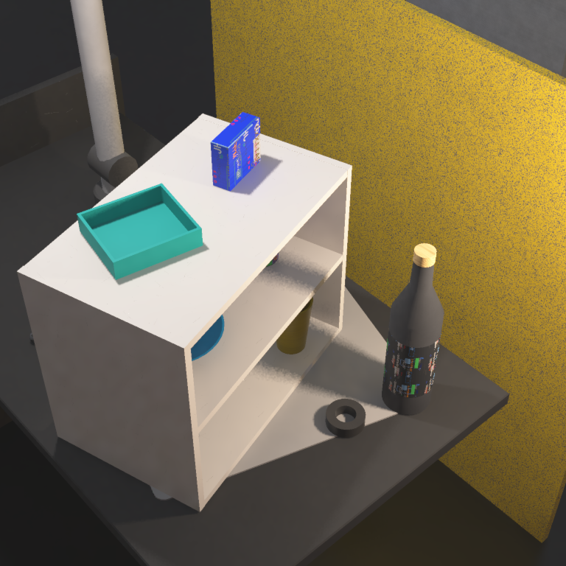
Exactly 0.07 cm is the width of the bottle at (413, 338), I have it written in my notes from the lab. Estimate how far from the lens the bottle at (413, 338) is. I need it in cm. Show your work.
0.07 cm can't be right, so I'll go by the picture.
Physical span: about 7.4 cm
Opposite edges: (389, 325), (440, 332)
Span in pixels = sqrt((440 - 389)^2 + (332 - 325)^2) = 51 px
Focal length: about 990 px
Distance from the camera = focal length * physical span / span in pixels = 990 * 7.4 / 51 = 143.6 cm
